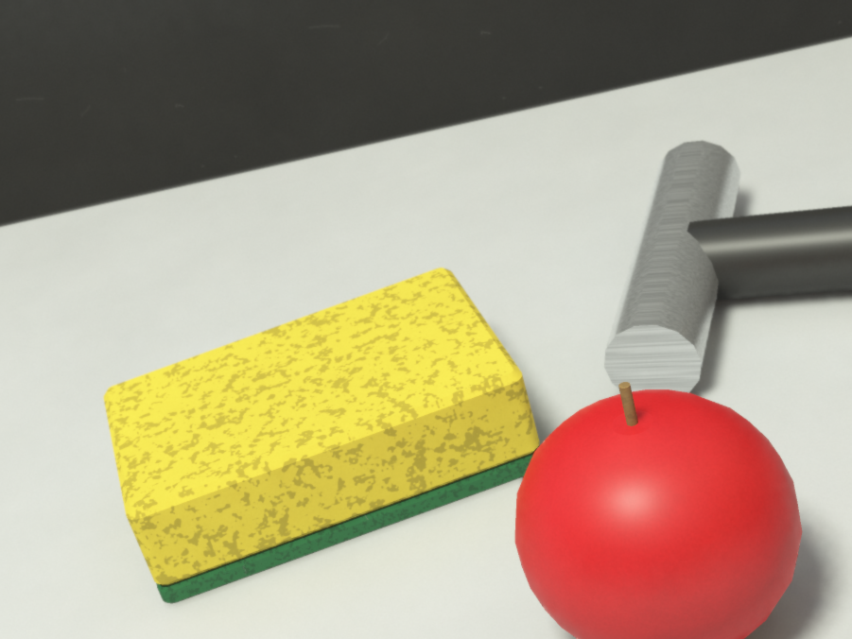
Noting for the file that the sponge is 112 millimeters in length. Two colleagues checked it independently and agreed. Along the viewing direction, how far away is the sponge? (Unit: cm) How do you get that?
True size ≈ 11.2 cm (your figure)
Edges: (123, 501), (512, 360)
Size in pixels = √((512 − 123)² + (501 − 360)²) = 414 px
Focal length ≈ 1580 px
Distance = focal length × true size ÷ size in pixels = 1580 × 11.2 ÷ 414 = 42.7 cm
